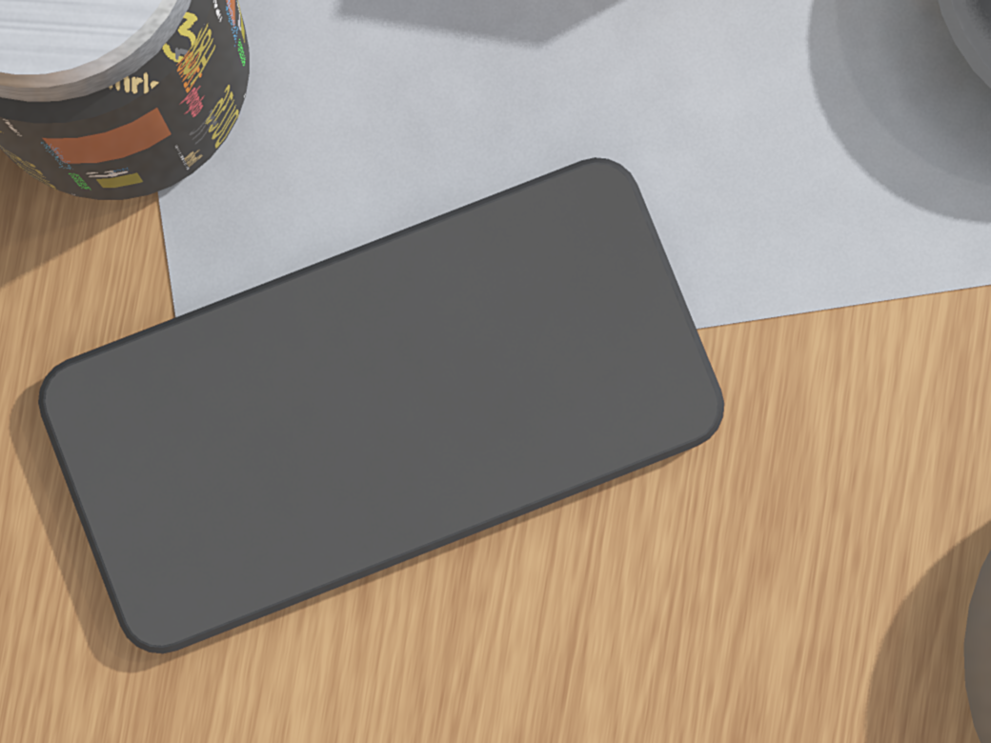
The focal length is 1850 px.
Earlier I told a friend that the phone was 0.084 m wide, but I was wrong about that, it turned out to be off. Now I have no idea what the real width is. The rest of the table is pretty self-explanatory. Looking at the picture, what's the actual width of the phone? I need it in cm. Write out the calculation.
Distance ≈ 43.7 cm
Edge pixels: (323, 260), (436, 548)
Span in pixels = √((436 - 323)² + (548 - 260)²) = 309 px
True span = distance × span in pixels / focal length = 43.7 × 309 / 1850 = 7.3 cm
